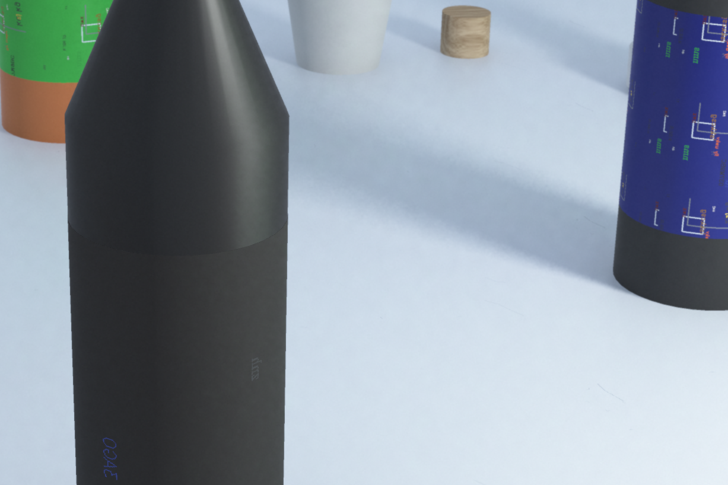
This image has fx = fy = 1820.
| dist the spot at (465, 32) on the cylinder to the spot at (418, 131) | 176 mm |
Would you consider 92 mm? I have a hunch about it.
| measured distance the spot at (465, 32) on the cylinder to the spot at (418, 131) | 176 mm |
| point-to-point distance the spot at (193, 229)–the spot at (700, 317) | 408 mm |
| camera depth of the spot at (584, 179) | 1113 mm |
